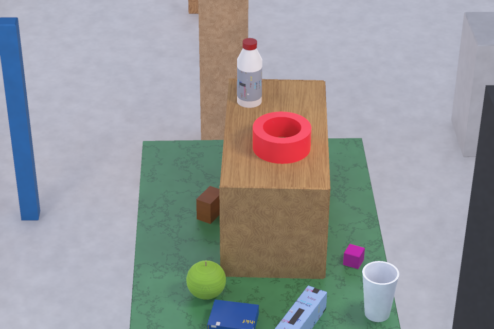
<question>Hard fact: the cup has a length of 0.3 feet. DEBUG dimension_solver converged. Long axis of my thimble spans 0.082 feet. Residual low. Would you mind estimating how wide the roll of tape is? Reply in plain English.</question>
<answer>0.3 feet</answer>
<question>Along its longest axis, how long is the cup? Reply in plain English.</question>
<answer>That's given as 0.3 feet.</answer>
